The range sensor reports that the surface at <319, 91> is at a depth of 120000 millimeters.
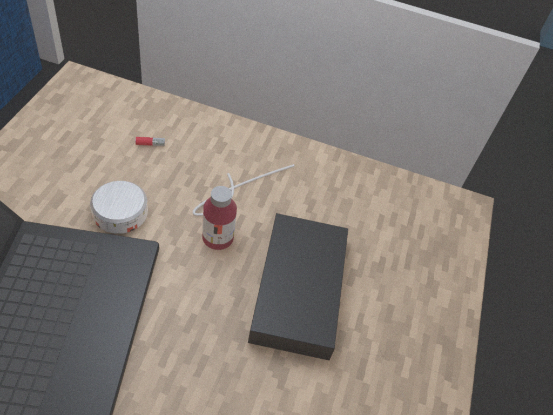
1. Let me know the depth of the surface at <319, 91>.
About 1372 millimeters, going by the photo. Is 120000 millimeters a typo?
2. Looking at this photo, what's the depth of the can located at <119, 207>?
883 millimeters
